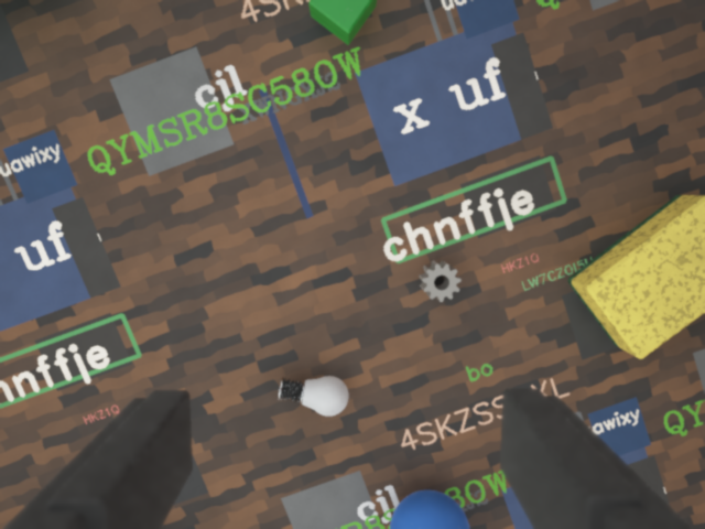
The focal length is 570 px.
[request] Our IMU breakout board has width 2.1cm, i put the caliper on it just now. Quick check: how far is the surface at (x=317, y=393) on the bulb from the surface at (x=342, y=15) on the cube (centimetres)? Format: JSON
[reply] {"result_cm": 24.7}
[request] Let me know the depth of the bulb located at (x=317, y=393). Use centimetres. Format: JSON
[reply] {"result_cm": 39.1}
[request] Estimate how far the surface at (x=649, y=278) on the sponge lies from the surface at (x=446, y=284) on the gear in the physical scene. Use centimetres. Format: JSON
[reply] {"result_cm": 13.2}
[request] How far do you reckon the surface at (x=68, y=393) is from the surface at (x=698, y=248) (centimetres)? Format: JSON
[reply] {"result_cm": 44.8}
